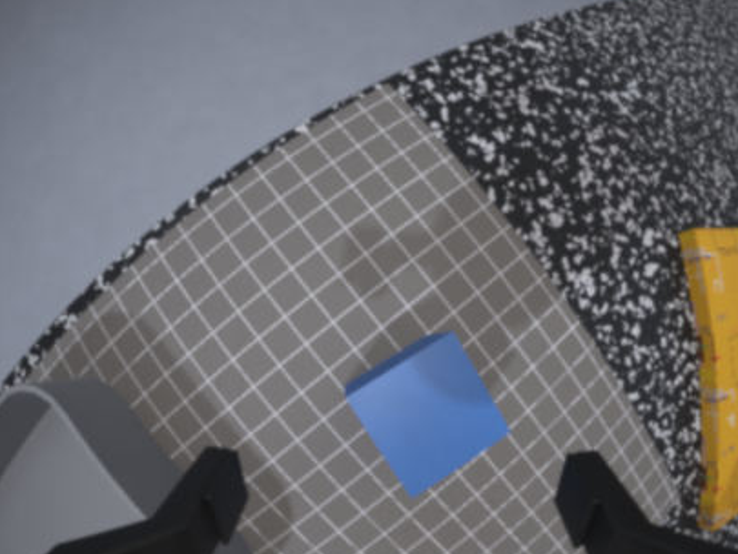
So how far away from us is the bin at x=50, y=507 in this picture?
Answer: 172 mm
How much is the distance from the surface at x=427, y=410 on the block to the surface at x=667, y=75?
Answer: 378 mm
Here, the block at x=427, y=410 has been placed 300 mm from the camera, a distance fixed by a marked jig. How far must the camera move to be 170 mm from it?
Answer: 130 mm
